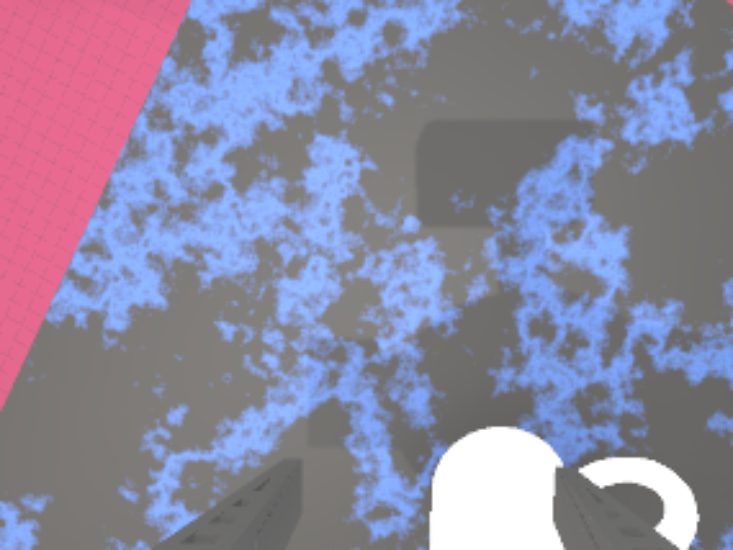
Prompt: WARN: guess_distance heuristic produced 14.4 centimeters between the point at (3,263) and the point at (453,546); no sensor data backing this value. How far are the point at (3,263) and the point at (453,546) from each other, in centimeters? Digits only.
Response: 114

